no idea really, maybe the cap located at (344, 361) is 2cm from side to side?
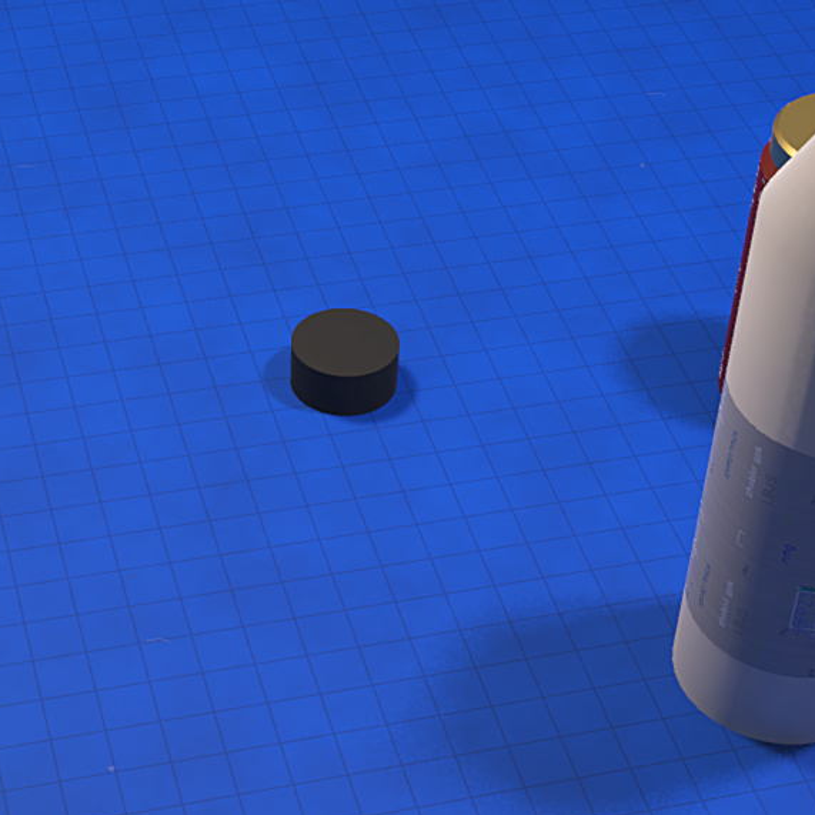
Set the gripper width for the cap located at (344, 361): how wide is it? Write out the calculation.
Distance: about 107.9 cm
Edge pixels: (291, 362), (397, 362)
Size in the image = 397 - 291 = 106 px
Focal length: about 2300 px
Physical size = distance * size in the image / focal length = 107.9 * 106 / 2300 = 5.0 cm
